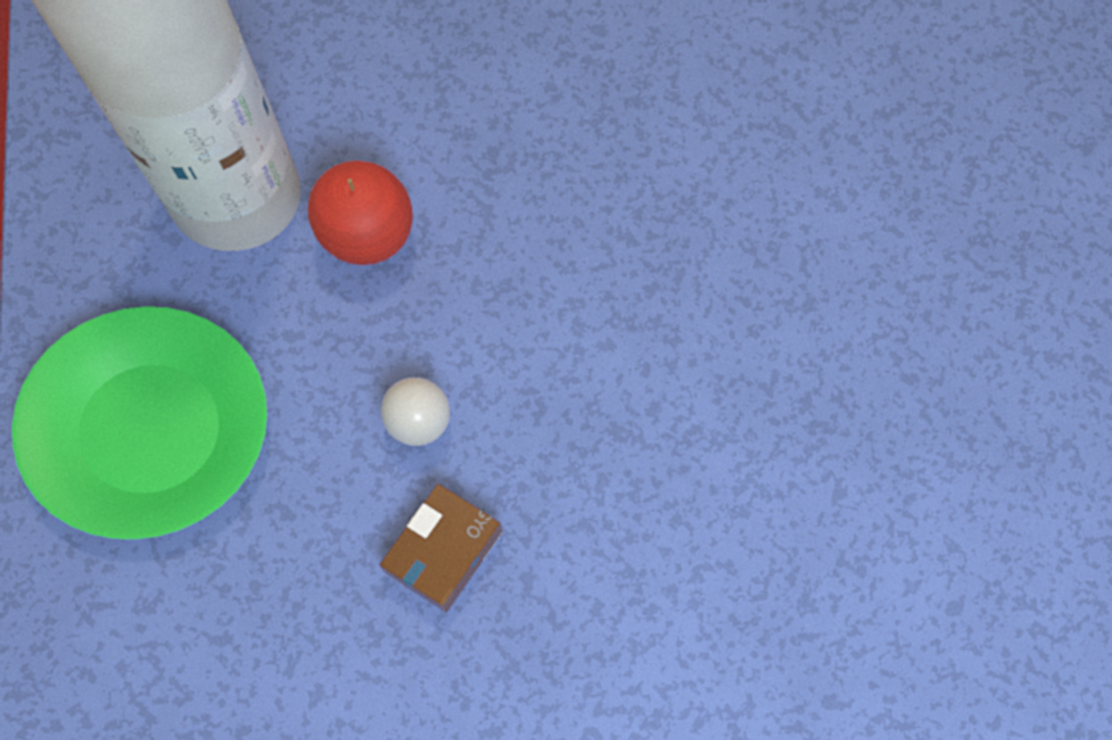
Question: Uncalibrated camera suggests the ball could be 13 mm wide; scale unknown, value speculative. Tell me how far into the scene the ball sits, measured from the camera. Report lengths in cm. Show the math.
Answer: Real size ~ 4.1 cm
Opposite edges: (381, 411), (449, 411)
Size in the image = 449 - 381 = 68 px
Focal length ~ 1220 px
Distance from the camera = focal length * real size / size in the image = 1220 * 4.1 / 68 = 73.6 cm
